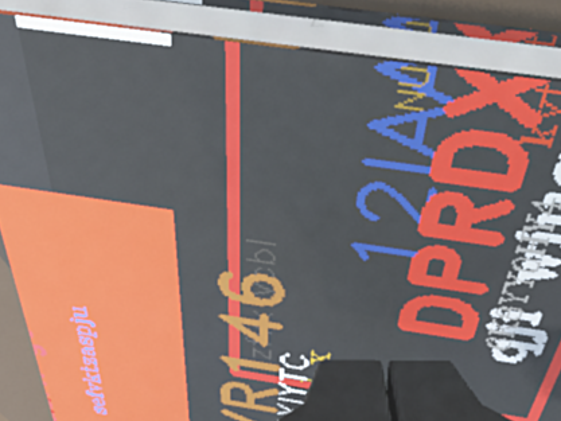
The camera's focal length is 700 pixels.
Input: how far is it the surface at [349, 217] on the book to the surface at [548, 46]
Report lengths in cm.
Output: About 3.1cm.
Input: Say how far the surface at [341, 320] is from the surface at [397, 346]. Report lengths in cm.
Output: About 0.9cm.
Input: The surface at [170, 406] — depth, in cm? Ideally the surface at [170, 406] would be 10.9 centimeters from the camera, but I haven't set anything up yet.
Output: About 11.9cm.
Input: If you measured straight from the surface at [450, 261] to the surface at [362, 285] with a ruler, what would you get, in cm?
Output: About 1.2cm.
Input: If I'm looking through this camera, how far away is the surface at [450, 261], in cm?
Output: About 8.9cm.
